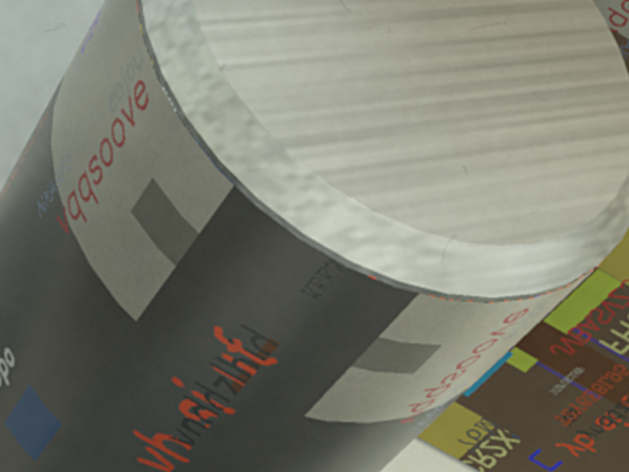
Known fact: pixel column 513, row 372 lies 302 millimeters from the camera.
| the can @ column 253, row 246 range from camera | 181 millimeters |
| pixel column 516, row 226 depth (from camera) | 186 millimeters |
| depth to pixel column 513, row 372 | 302 millimeters |
